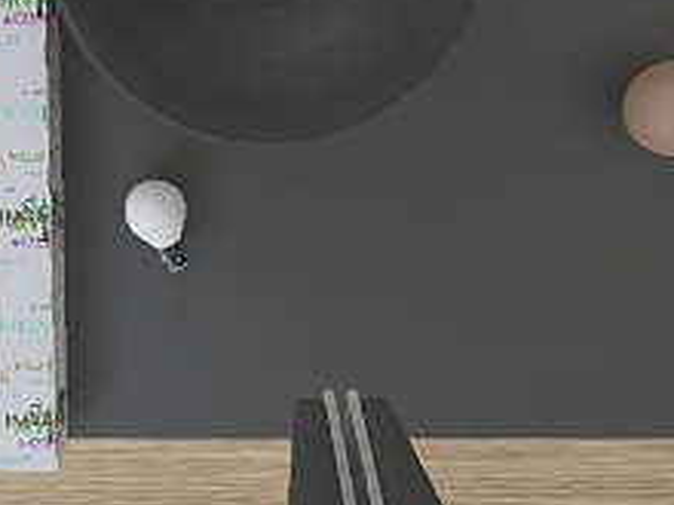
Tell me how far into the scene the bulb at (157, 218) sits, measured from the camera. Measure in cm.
36.9 cm

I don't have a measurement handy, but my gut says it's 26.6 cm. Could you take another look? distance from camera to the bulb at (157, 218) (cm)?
36.9 cm

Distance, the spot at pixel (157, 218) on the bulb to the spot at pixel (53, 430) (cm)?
10.9 cm

